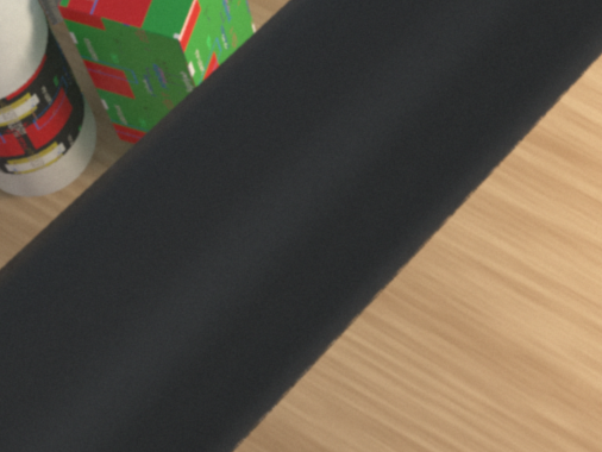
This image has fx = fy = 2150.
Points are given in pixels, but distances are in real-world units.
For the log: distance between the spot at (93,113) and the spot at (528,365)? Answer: I'd say 11.9 in.
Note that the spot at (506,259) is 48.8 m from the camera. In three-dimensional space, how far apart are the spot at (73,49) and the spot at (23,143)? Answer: Just about 5 in.
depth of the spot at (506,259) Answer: That 48.8 m doesn't fit this picture. I'd estimate 48.8 in.
